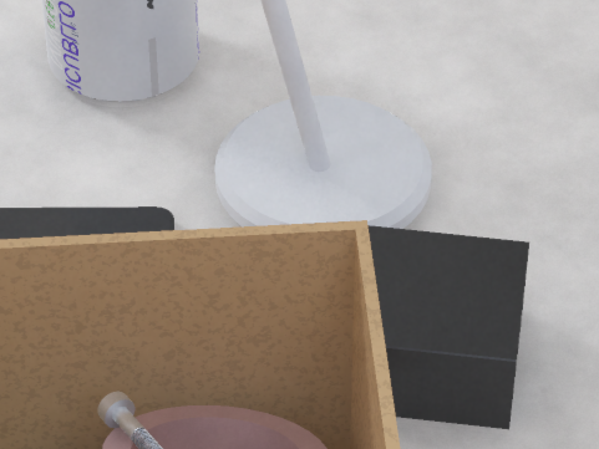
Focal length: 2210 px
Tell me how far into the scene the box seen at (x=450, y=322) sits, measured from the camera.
approximately 42.5 inches
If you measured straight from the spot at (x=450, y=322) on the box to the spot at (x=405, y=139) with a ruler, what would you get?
approximately 7 inches
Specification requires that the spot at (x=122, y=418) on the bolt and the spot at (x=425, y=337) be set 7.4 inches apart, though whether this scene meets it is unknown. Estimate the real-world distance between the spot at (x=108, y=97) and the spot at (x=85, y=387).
approximately 11.8 inches
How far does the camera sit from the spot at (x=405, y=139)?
approximately 48.4 inches
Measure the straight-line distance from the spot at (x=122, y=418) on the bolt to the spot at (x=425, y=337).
approximately 6.9 inches
